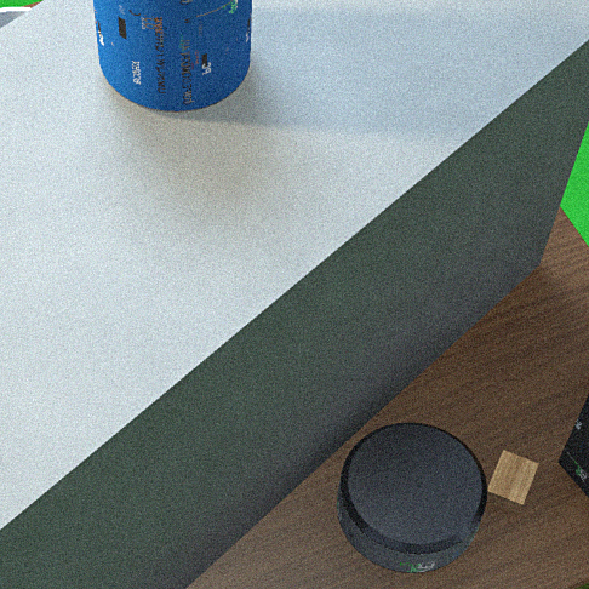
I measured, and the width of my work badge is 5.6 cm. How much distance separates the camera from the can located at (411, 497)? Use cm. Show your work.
Real size ≈ 8.4 cm
Opposite edges: (339, 479), (482, 515)
Size in pixels = √((482 − 339)² + (515 − 479)²) = 147 px
Focal length ≈ 1370 px
Depth = focal length × real size ÷ size in pixels = 1370 × 8.4 ÷ 147 = 78.3 cm
